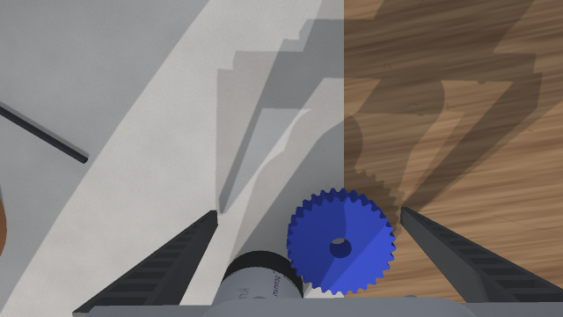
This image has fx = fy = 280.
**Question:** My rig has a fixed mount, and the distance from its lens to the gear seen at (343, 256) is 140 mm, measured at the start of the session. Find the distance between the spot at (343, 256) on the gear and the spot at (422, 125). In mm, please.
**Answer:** 75 mm

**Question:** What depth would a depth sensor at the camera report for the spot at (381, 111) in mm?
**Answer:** 136 mm

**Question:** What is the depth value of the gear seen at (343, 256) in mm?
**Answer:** 140 mm

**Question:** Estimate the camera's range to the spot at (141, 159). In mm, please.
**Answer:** 149 mm

